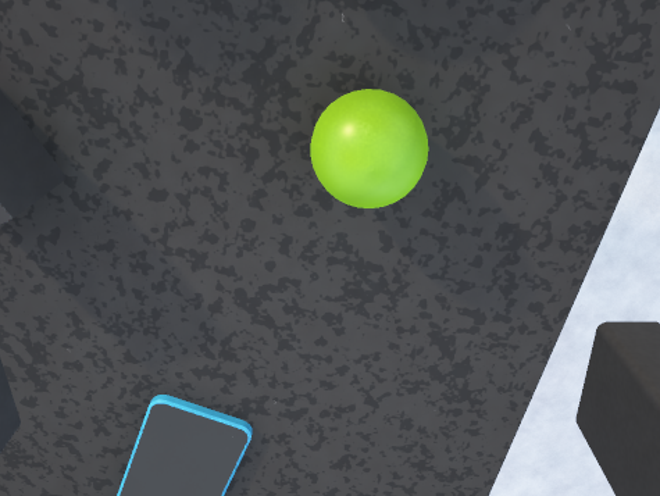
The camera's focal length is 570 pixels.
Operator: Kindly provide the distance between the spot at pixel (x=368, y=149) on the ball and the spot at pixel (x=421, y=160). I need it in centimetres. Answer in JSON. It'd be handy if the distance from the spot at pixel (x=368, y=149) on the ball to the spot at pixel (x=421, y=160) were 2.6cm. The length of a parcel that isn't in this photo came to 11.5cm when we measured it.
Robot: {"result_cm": 2.9}
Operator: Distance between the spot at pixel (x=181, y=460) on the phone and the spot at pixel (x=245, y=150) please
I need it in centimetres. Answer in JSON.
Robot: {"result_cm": 23.2}
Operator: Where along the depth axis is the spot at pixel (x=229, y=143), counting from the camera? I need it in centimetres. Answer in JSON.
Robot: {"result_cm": 30.7}
